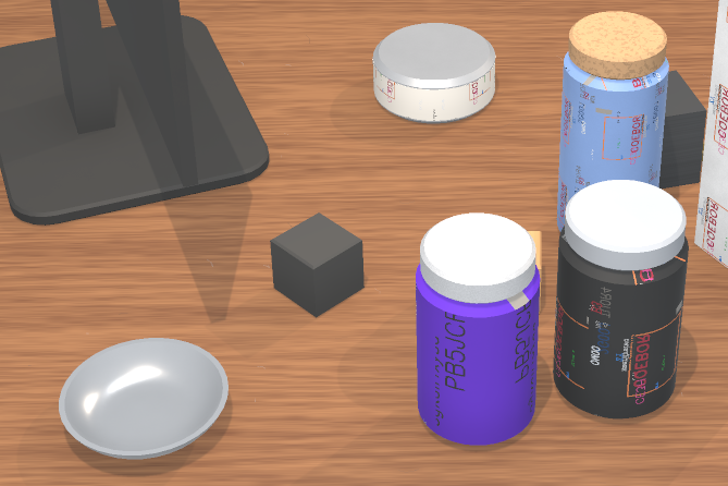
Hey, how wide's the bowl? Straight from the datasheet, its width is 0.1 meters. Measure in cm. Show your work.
Actual size ≈ 10.0 cm (from the question)
No estimate is needed, so the answer is 10.0 cm.
